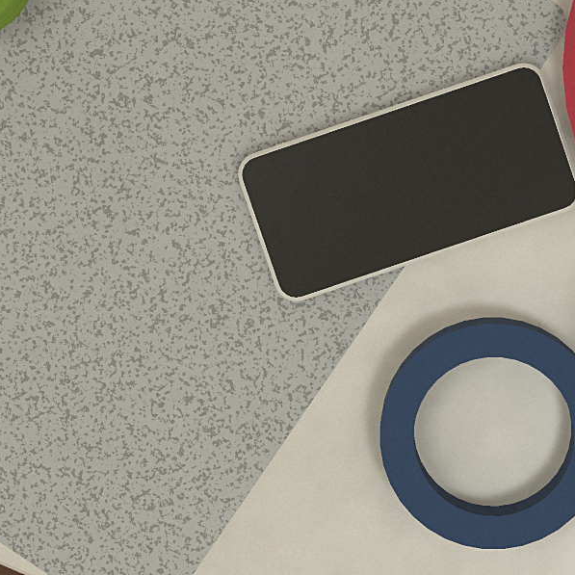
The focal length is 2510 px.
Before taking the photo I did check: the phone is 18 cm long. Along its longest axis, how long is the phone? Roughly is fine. 18 cm.
